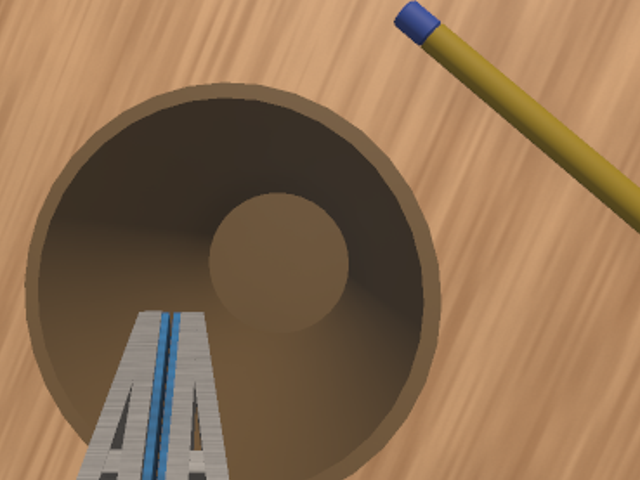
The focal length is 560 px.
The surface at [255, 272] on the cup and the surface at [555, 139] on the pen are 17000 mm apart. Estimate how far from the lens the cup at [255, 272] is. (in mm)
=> 206 mm
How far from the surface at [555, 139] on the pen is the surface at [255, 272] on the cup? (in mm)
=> That 17000 mm doesn't fit this picture. I'd estimate 109 mm.
